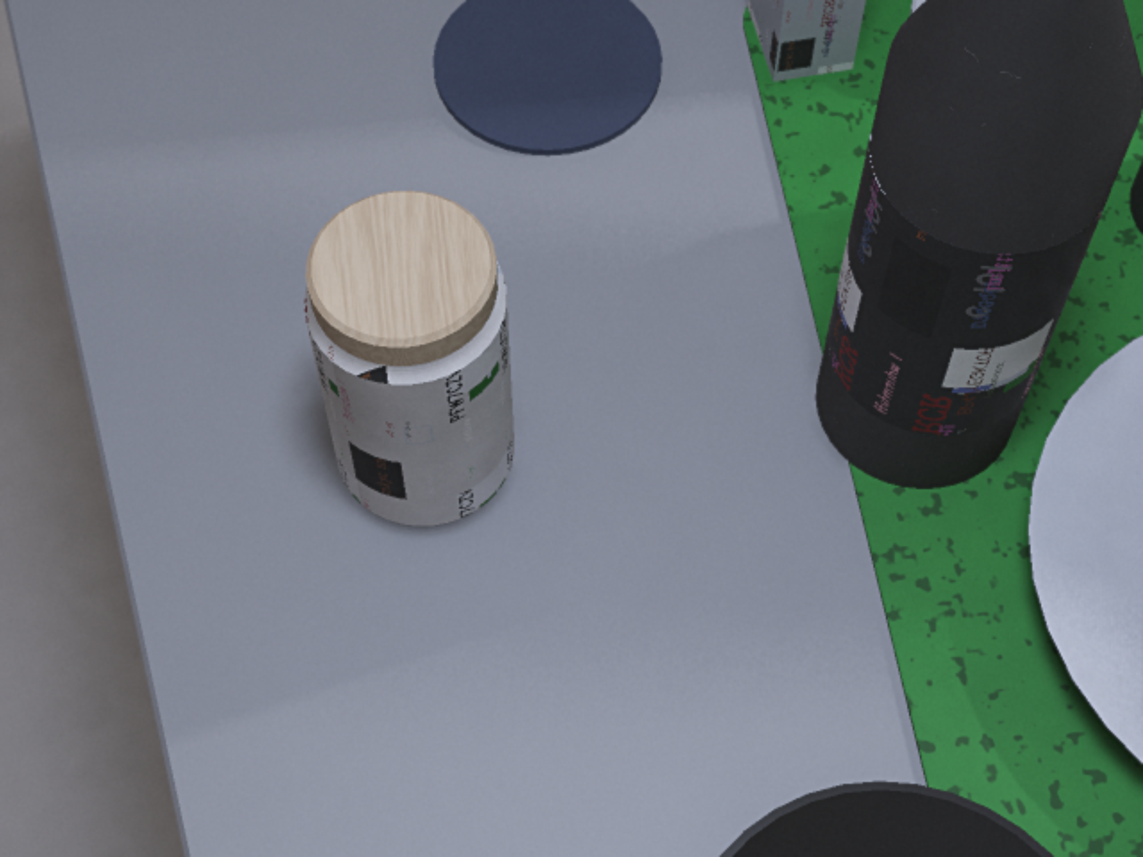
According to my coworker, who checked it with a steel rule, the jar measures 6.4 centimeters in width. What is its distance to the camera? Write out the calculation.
Physical span ≈ 6.4 cm (given)
Edges: (316, 363), (508, 353)
Span in the image = sqrt((508 - 316)^2 + (363 - 353)^2) = 192 px
Focal length ≈ 1880 px
Distance from the camera = focal length * physical span / span in the image = 1880 * 6.4 / 192 = 62.7 cm
